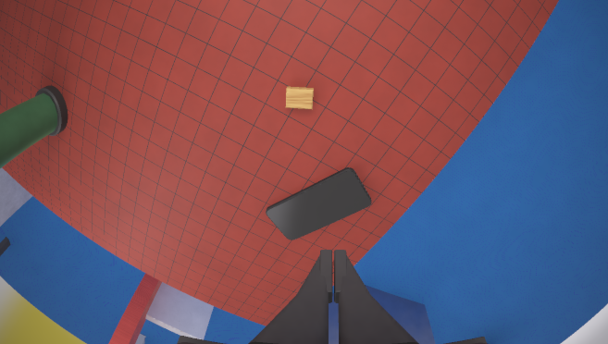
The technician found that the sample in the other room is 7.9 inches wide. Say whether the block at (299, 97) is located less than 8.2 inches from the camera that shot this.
Nope.
